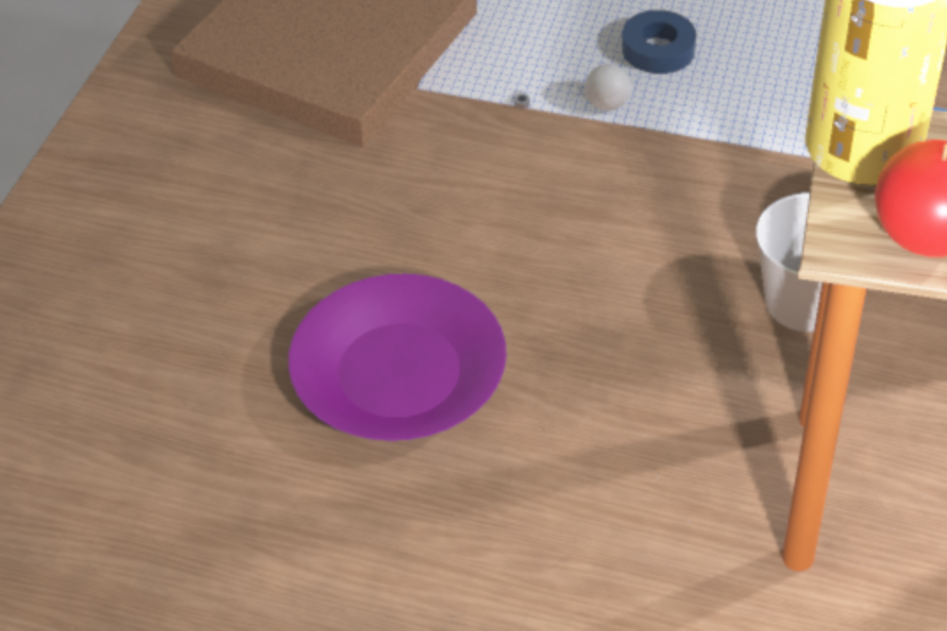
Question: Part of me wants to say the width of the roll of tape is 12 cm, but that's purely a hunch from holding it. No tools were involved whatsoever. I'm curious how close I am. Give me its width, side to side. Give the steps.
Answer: Distance from the camera ≈ 163.9 cm
Endpoints: (622, 41), (695, 41)
Size in the image = 695 - 622 = 73 px
Focal length ≈ 1860 px
Physical size = distance from the camera · size in the image / focal length = 163.9 · 73 / 1860 = 6.4 cm
